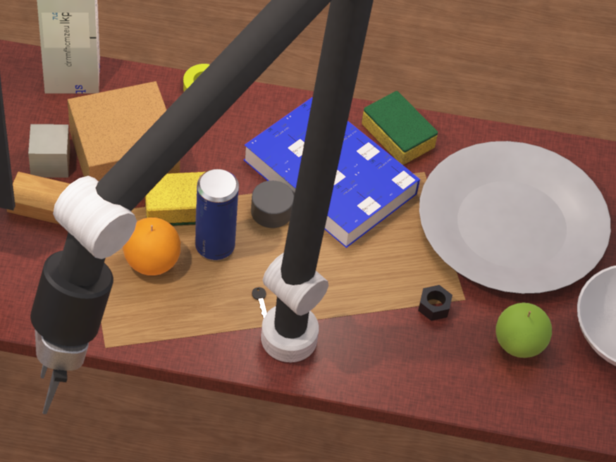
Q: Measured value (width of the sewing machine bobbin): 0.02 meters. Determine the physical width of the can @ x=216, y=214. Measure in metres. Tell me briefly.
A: In reality, the can @ x=216, y=214 is 0.05 meters wide.
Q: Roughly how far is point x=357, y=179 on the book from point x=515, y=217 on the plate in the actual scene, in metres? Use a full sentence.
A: The vector from point x=357, y=179 on the book to point x=515, y=217 on the plate has a length of 0.22 meters.
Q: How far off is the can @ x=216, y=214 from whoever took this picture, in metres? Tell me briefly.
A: The camera is separated from the can @ x=216, y=214 by 2.09 meters.
